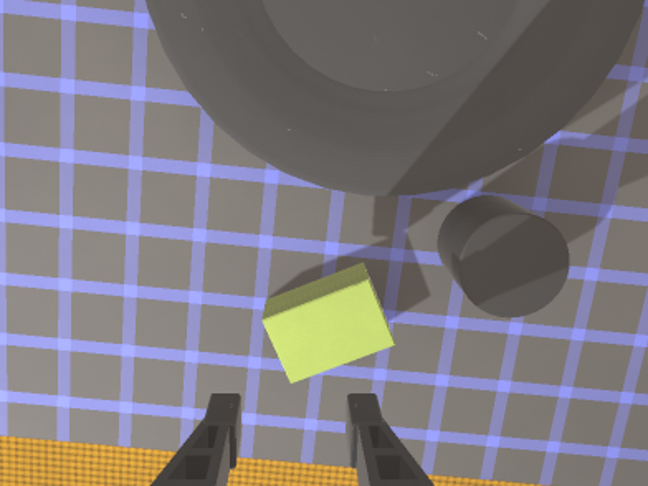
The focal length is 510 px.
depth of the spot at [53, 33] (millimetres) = 189
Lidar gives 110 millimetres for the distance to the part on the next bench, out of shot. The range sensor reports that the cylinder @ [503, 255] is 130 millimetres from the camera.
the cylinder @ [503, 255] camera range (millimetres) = 130
